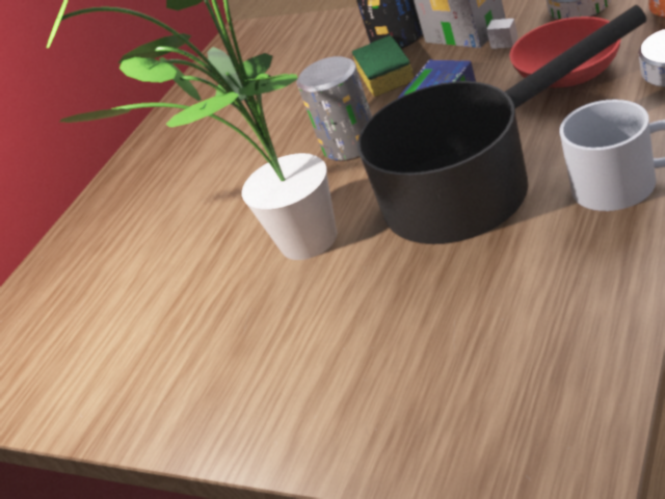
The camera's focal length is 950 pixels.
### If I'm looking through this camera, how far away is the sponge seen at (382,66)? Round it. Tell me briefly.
Estimated at 50 inches.

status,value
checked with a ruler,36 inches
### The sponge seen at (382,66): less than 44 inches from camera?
yes

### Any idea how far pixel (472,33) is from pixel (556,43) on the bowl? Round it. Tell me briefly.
4 inches

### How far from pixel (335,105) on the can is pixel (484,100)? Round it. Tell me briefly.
I get 5 inches.

